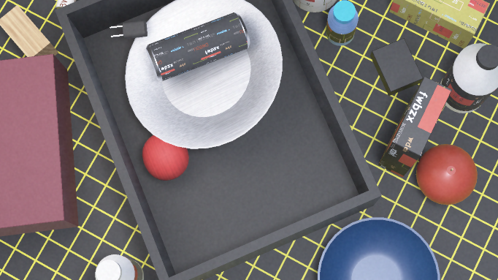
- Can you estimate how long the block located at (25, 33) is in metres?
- 0.08m
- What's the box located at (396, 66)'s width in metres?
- 0.05m
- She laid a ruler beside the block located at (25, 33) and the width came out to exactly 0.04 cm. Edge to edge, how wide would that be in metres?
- It looks closer to 0.04m, so I'd double-check that 0.04 cm.
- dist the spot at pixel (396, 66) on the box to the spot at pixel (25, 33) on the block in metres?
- 0.53m
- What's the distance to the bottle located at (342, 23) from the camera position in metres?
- 1.34m
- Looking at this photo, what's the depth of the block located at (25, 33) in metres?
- 1.38m
